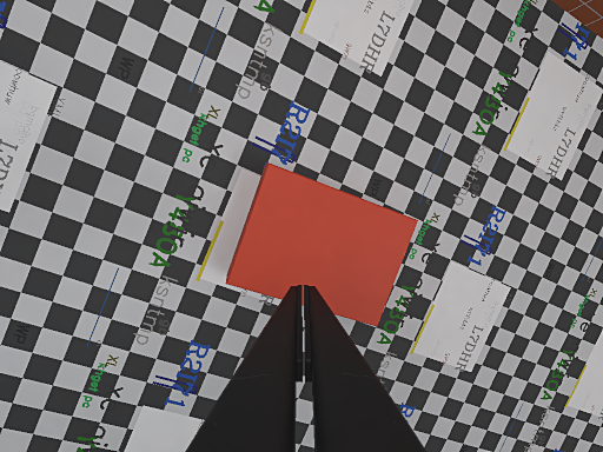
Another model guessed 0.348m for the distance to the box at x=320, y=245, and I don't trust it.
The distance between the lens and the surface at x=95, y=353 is 0.188m.
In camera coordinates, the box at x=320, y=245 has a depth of 0.184m.
